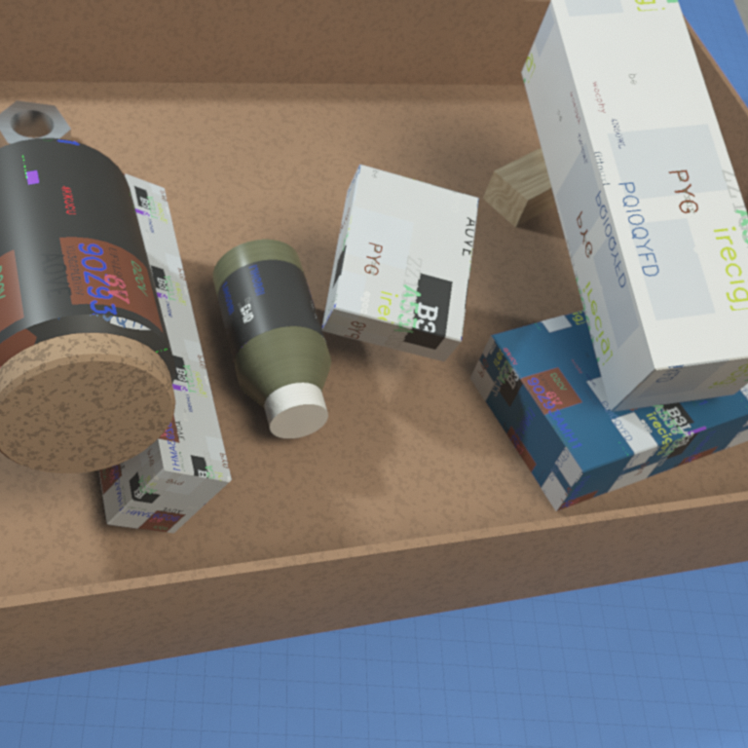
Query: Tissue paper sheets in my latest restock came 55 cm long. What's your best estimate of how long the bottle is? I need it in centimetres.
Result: Maybe 11 cm.
